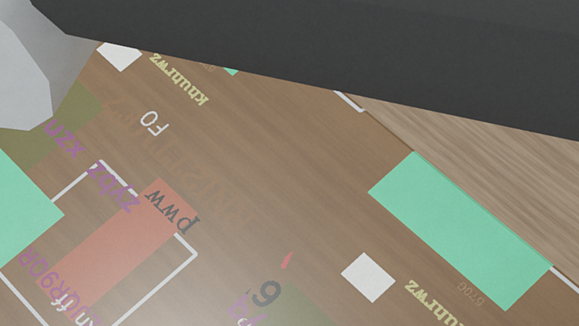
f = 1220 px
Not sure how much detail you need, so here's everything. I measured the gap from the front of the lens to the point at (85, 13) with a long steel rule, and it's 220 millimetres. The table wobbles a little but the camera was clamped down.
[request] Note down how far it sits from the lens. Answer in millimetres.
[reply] It's 220 millimetres.
